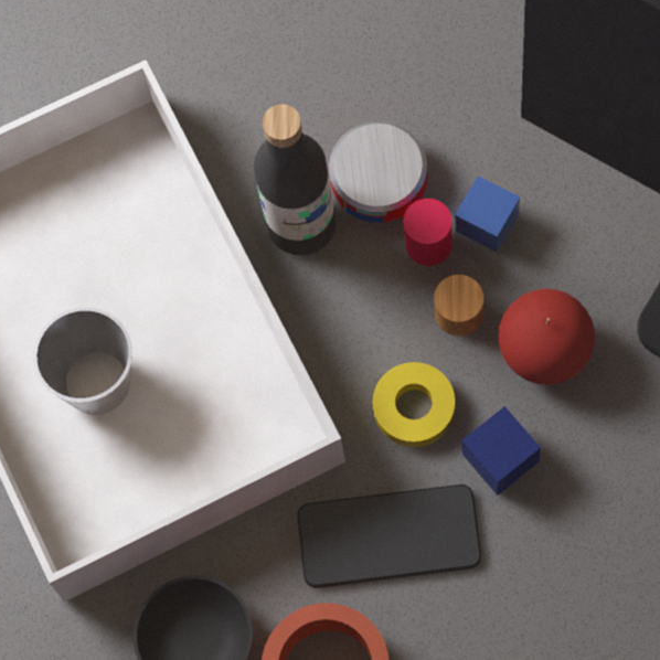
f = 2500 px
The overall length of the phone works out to 0.15 metres.
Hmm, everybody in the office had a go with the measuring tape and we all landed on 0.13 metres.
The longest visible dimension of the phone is 0.13 metres.
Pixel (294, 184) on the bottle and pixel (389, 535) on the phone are 0.27 metres apart.
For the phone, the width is 0.06 metres.
